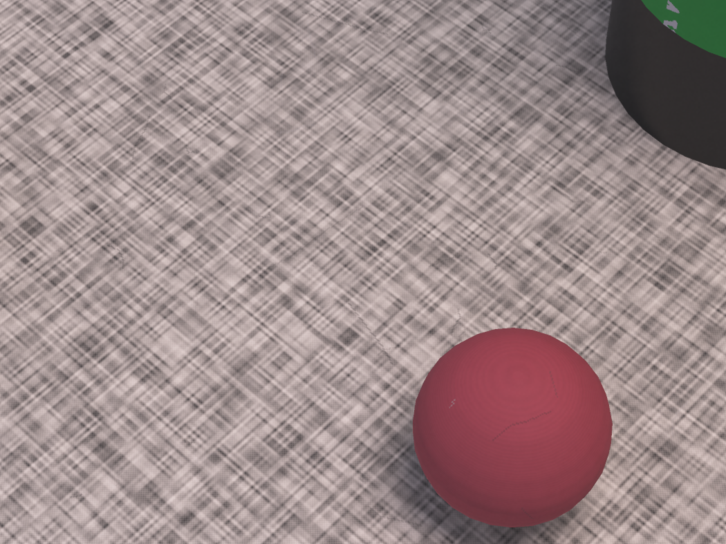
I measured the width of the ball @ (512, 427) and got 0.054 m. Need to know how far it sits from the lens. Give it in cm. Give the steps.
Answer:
Physical size: about 5.4 cm (given)
Endpoints: (413, 415), (611, 439)
Size in pixels = sqrt((611 - 413)^2 + (439 - 415)^2) = 199 px
Focal length: about 1760 px
Distance from the camera = focal length * physical size / size in pixels = 1760 * 5.4 / 199 = 47.8 cm
